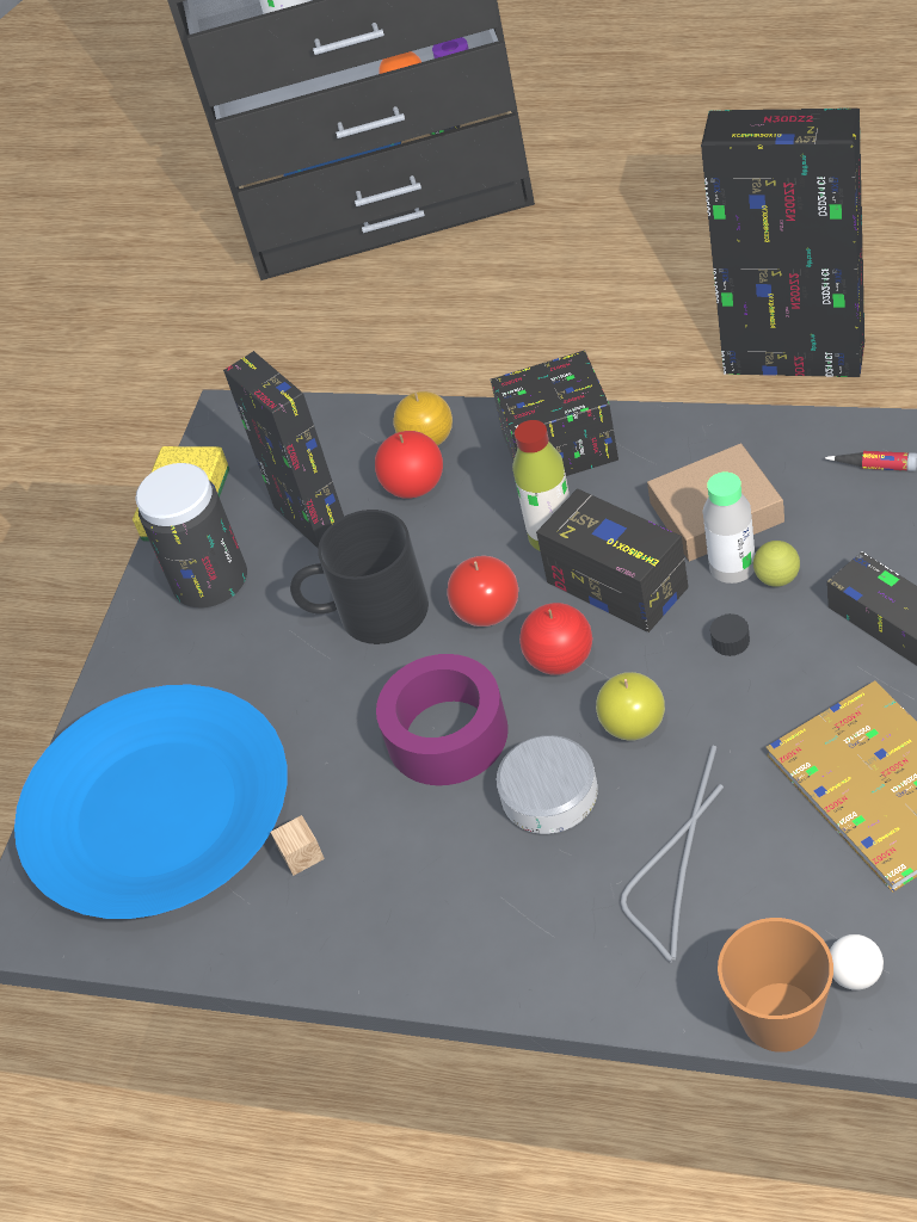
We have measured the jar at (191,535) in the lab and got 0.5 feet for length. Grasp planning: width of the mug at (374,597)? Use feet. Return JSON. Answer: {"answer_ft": 0.4}
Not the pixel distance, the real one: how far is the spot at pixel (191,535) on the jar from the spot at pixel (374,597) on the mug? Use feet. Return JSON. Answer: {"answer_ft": 0.6}
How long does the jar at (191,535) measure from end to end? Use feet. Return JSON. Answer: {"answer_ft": 0.5}
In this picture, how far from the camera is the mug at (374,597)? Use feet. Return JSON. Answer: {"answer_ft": 6}
